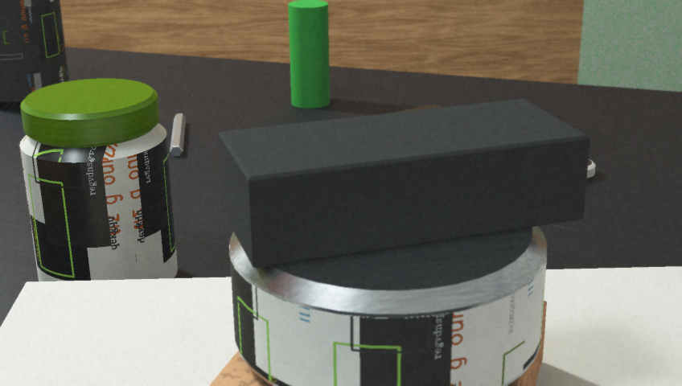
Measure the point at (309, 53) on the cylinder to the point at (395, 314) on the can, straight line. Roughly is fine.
~20 in
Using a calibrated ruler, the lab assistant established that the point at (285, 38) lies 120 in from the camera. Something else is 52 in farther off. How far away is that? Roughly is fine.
172 in
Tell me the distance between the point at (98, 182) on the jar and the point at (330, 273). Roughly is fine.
~8 in
